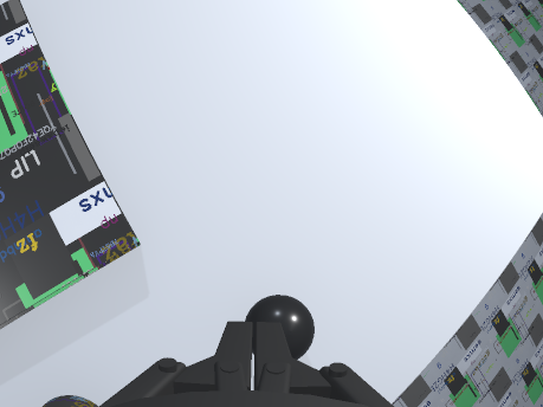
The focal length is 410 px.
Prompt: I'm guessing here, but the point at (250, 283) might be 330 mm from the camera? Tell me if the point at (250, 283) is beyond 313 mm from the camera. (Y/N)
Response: N

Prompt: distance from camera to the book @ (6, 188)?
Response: 215 mm

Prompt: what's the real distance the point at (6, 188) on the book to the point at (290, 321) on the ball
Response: 188 mm

